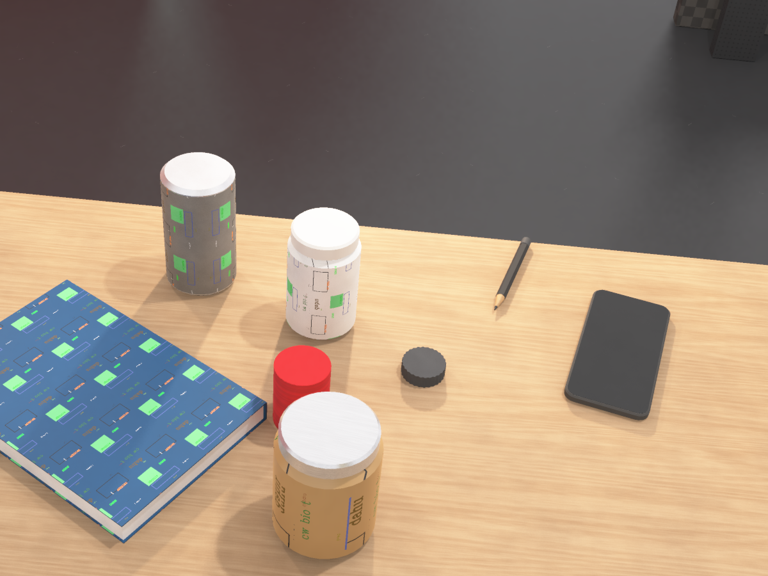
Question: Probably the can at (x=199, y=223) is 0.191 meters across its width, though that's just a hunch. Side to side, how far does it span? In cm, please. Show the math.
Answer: Depth ≈ 99.8 cm
Endpoints: (163, 224), (235, 223)
Apparent size = sqrt((235 - 163)^2 + (224 - 223)^2) = 72 px
Focal length ≈ 1110 px
Actual size = depth * apparent size / focal length = 99.8 * 72 / 1110 = 6.5 cm
